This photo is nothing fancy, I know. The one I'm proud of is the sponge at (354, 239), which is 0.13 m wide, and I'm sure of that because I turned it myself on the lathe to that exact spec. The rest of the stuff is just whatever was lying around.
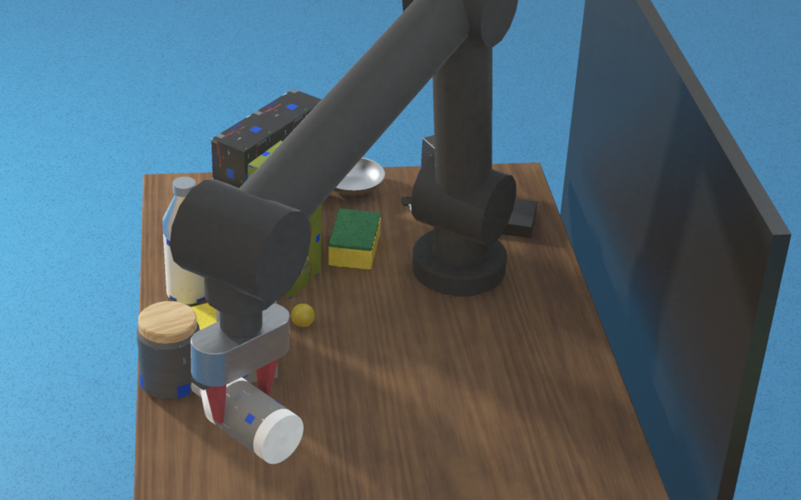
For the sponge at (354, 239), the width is 0.13 m.
